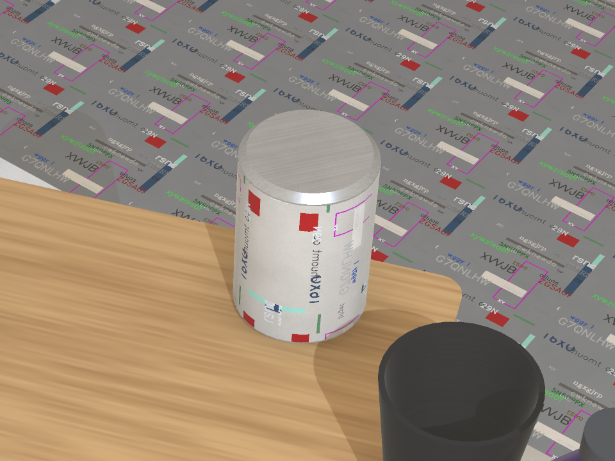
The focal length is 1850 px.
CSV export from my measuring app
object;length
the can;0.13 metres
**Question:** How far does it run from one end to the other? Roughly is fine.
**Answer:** 0.13 metres

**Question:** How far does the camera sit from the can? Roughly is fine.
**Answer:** 0.97 metres

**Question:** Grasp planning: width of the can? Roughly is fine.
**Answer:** 0.07 metres

